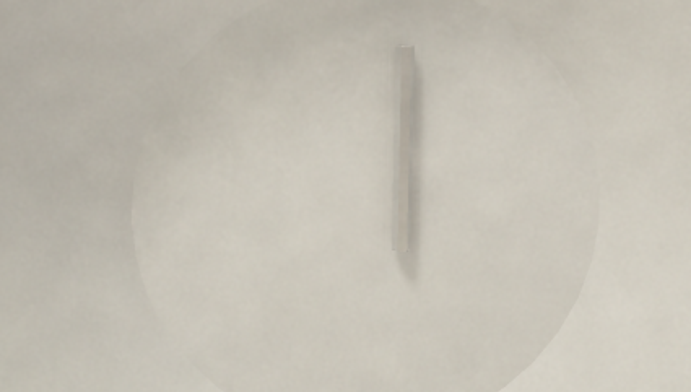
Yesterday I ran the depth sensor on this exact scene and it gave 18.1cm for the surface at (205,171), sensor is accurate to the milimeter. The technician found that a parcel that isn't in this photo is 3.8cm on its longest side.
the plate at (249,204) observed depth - 18.3cm.
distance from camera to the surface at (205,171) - 18.1cm.
